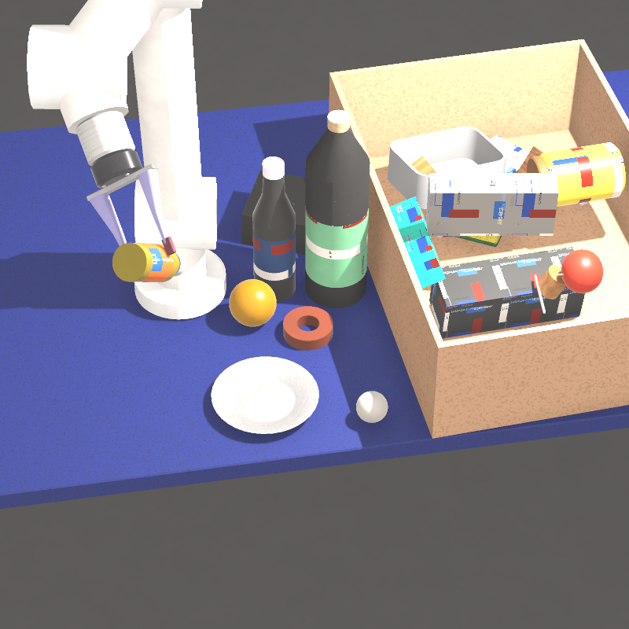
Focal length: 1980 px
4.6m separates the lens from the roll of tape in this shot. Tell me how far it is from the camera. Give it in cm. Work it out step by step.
Distance = 460.0 cm (as stated)
Answer: 460.0 cm
